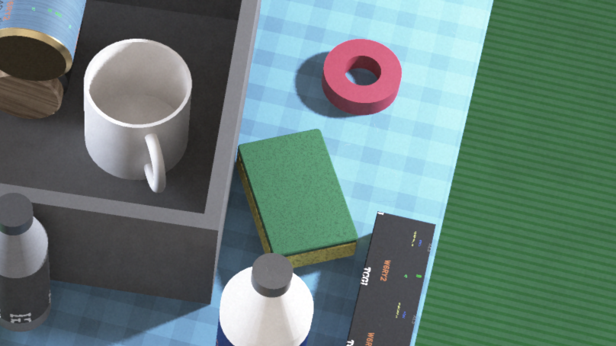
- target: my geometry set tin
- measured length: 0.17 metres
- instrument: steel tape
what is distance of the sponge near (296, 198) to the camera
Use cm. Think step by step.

Actual span ~ 7.8 cm
Endpoints: (252, 213), (339, 185)
Span in pixels = sqrt((339 - 252)**2 + (213 - 185)**2) = 91 px
Focal length ~ 1890 px
Depth = focal length * actual span / span in pixels = 1890 * 7.8 / 91 = 162.0 cm
